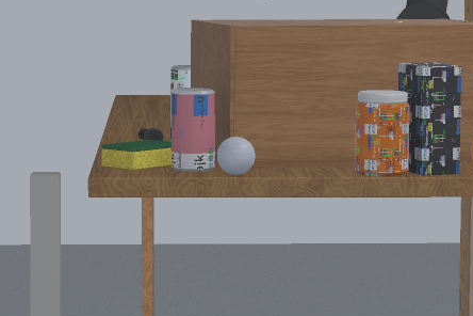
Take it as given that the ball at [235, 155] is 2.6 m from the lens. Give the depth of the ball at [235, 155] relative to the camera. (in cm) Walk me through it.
Depth = 260.0 cm (as stated)
So the depth is 260.0 cm.
